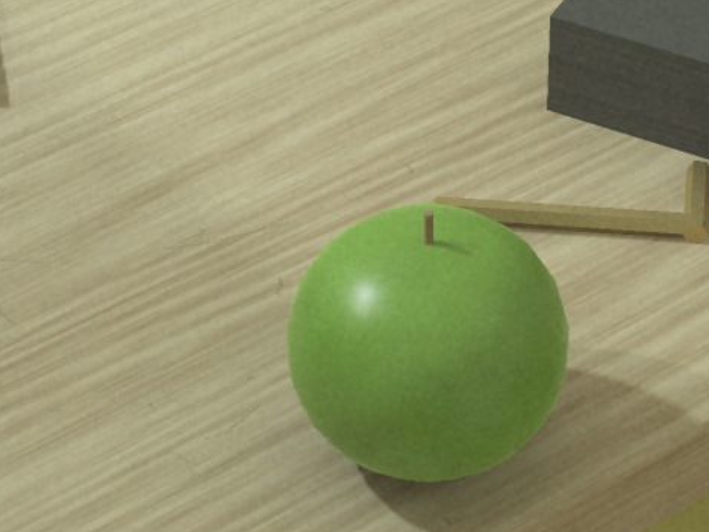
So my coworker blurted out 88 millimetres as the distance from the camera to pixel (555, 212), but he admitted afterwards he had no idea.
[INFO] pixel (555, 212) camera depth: 1041 millimetres
